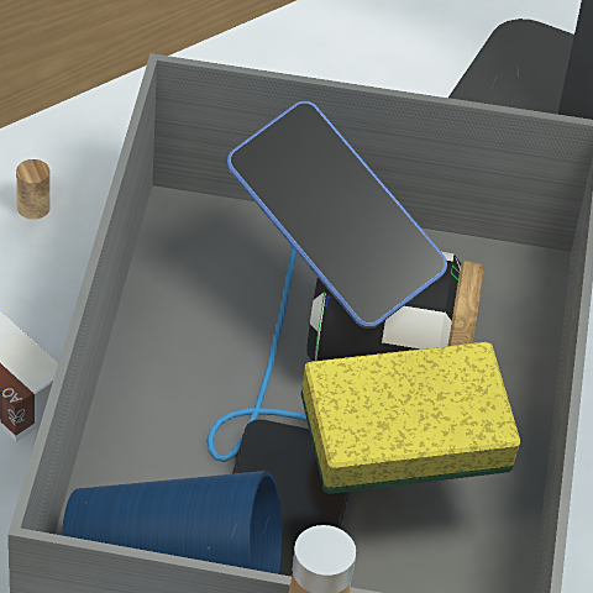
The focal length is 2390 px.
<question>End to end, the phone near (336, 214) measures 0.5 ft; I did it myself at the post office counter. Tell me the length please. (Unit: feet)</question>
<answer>0.5 ft</answer>
